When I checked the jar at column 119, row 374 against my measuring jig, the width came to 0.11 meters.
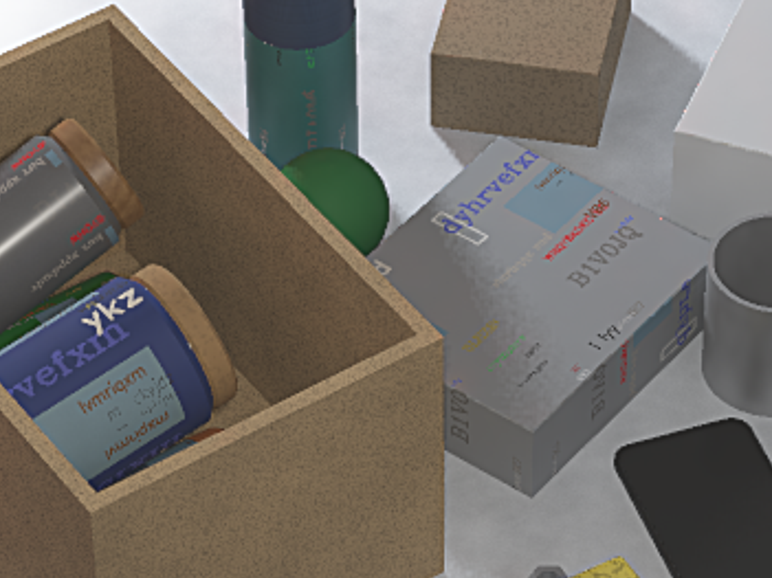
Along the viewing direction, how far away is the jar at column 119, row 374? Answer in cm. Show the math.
Physical size ≈ 11.0 cm (as stated)
Edges: (40, 427), (208, 319)
Size in pixels = √((208 - 40)² + (427 - 319)²) = 200 px
Focal length ≈ 4350 px
Distance from the camera = focal length · physical size / size in pixels = 4350 · 11.0 / 200 = 239.2 cm
